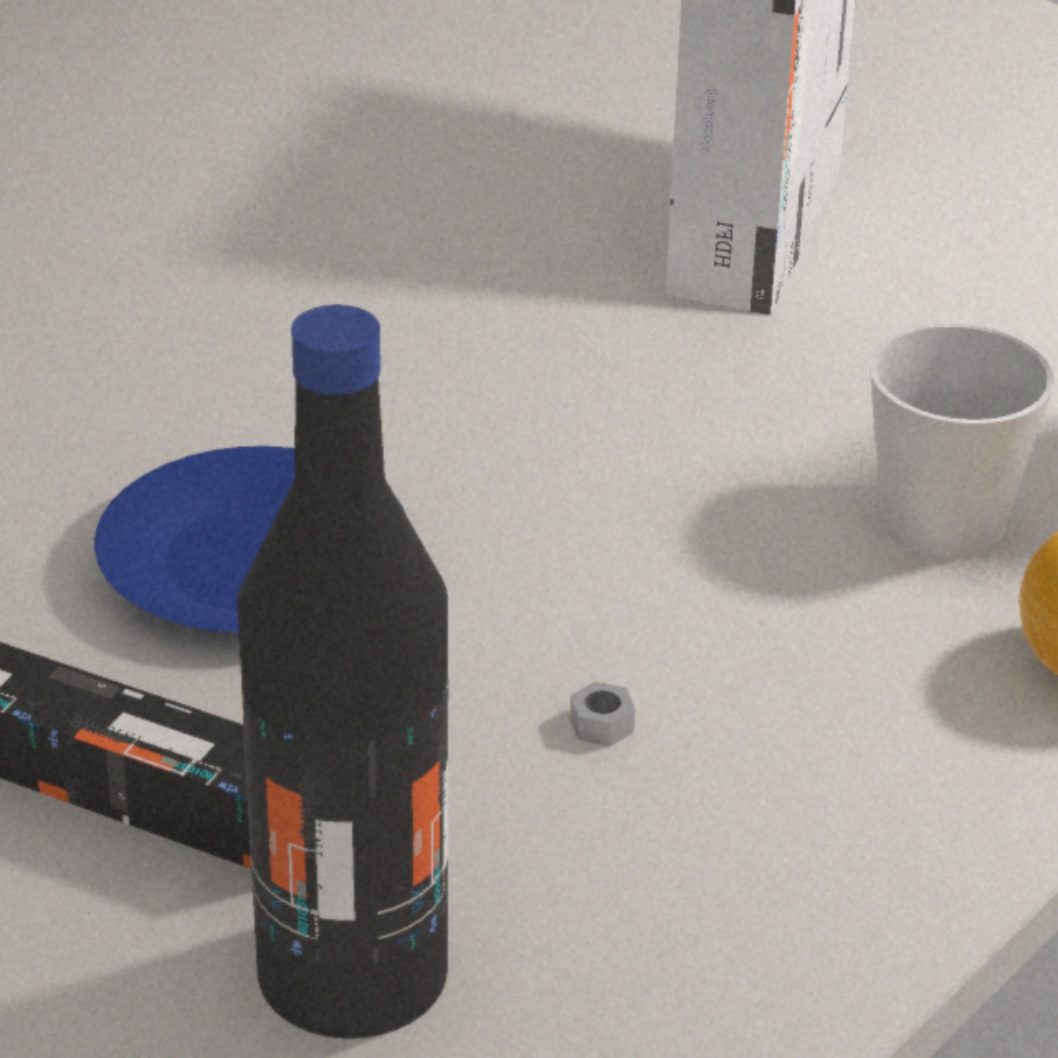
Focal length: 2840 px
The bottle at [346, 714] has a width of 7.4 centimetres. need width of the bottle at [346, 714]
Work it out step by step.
Actual size = 7.4 cm (given)
No estimate is needed, so the answer is 7.4 cm.
